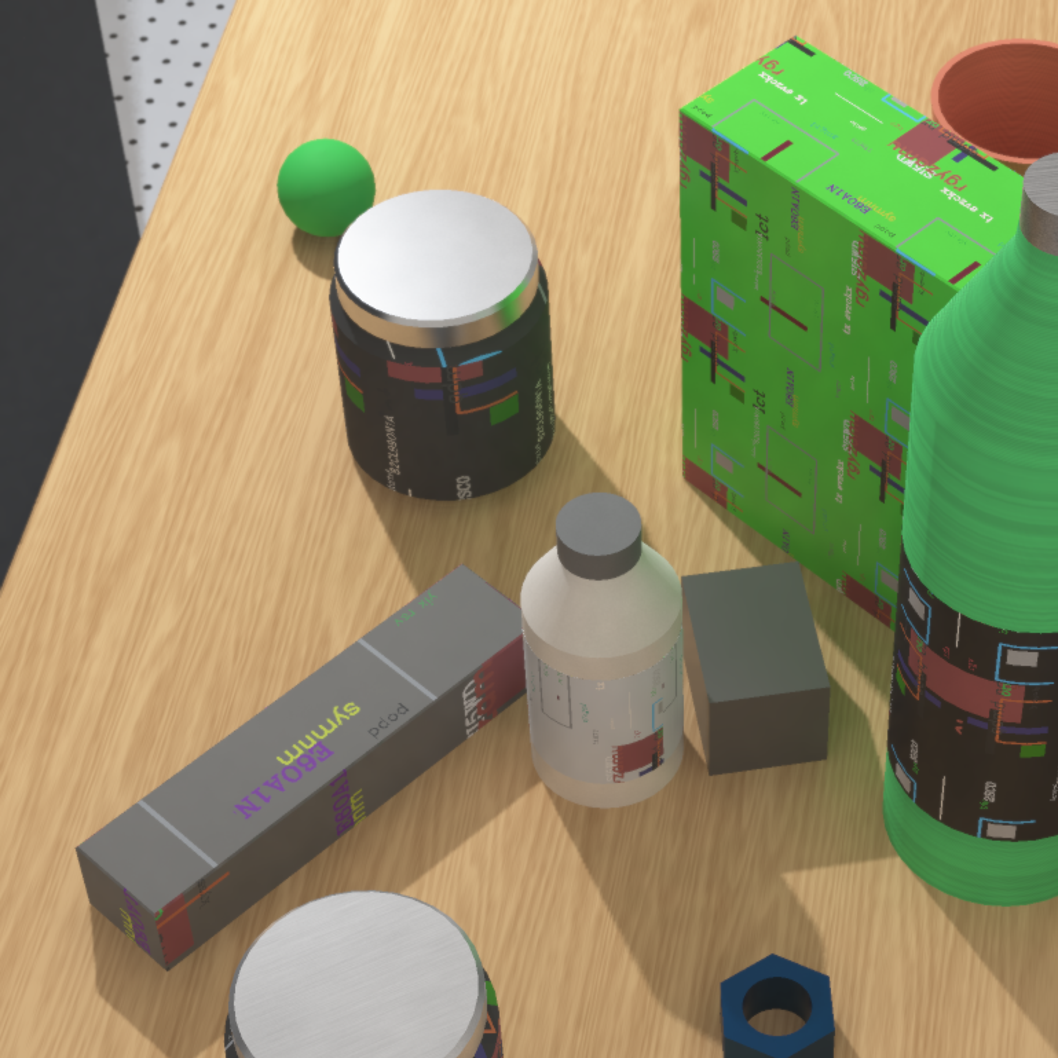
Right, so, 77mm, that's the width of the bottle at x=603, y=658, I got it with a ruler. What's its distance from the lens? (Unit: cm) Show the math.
Physical size = 7.7 cm (from the question)
Edges: (524, 651), (681, 648)
Size in pixels = sqrt((681 - 524)**2 + (651 - 648)**2) = 157 px
Focal length ~ 3000 px
Depth = focal length * physical size / size in pixels = 3000 * 7.7 / 157 = 147.1 cm
